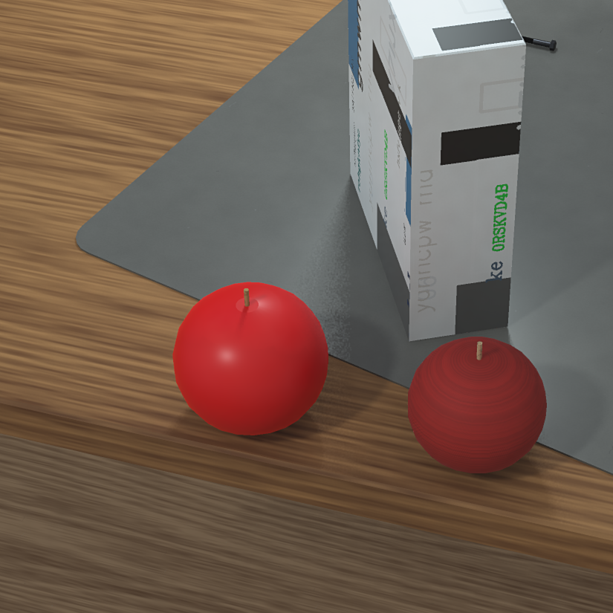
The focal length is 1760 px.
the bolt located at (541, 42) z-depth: 118.6 cm
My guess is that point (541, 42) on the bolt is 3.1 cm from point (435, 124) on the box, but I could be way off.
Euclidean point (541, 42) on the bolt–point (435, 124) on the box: 33.3 cm
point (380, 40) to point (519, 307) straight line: 17.6 cm
